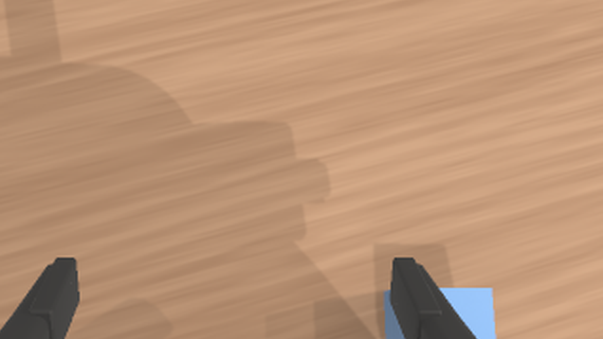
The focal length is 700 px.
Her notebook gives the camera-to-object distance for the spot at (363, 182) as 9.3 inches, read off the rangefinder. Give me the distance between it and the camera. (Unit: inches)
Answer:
9.3 inches.
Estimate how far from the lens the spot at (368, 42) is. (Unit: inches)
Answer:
Around 9.8 inches.
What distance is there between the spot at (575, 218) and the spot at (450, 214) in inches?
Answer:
Around 1.8 inches.
